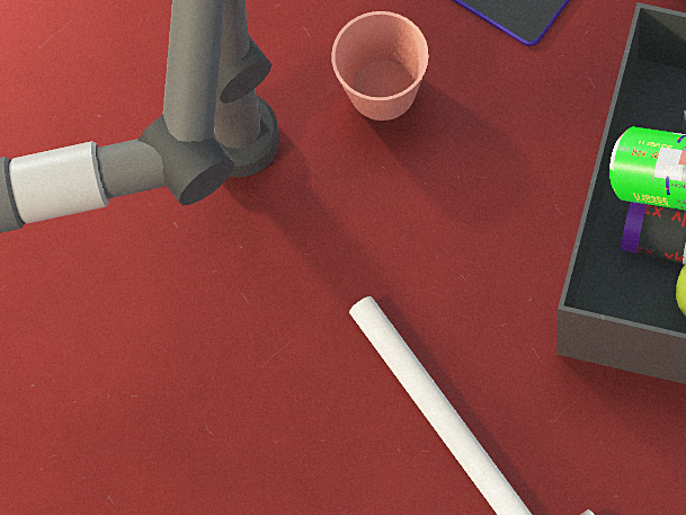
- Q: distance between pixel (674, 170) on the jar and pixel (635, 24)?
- About 0.5 feet apart.
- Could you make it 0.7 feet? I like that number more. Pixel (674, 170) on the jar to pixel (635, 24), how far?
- ~0.5 feet
